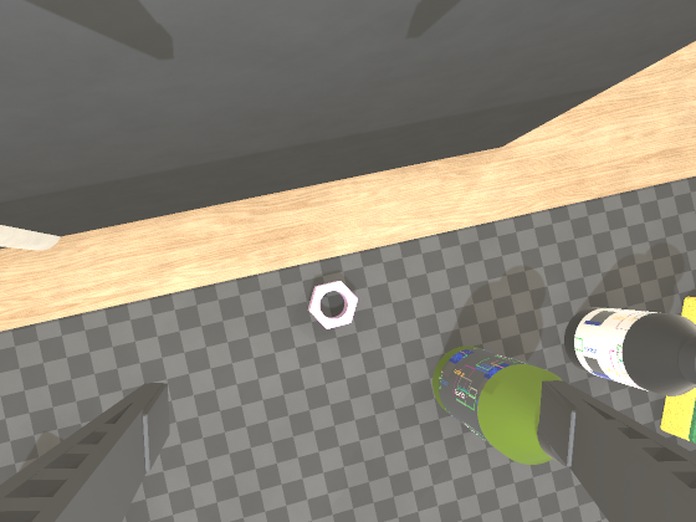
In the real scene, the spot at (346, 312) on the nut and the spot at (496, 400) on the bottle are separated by 0.129 m, point to point.
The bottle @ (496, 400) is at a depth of 0.326 m.
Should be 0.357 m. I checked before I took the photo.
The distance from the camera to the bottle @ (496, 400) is 0.357 m.
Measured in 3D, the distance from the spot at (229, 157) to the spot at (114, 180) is 0.17 m.
